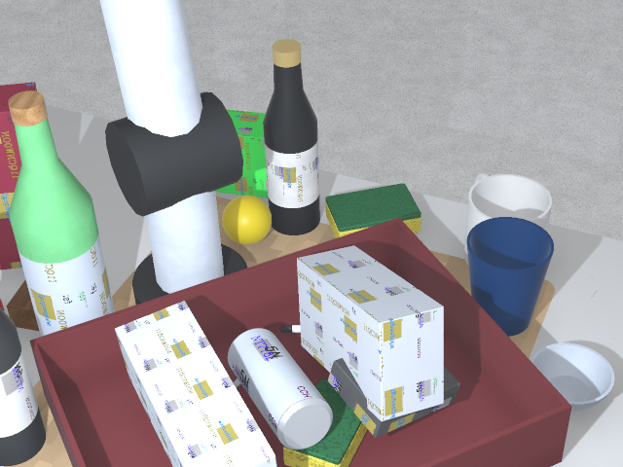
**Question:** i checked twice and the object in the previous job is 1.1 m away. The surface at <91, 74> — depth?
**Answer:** 3.114 m

